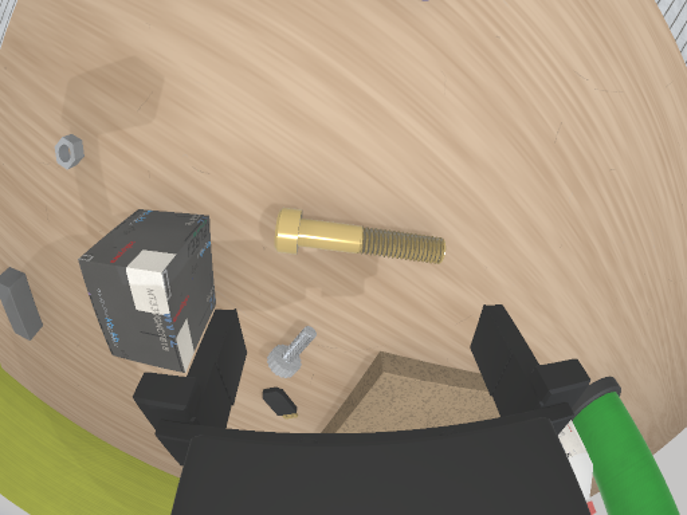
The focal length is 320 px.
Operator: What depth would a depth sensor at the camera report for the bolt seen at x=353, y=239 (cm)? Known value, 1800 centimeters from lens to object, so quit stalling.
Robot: It looks closer to 17 centimeters, so I'd double-check that 1800 centimeters.
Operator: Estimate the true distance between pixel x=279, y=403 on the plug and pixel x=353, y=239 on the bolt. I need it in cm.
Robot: 17.6 centimeters.
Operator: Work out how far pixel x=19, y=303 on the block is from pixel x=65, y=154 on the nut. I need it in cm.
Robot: 17 centimeters.
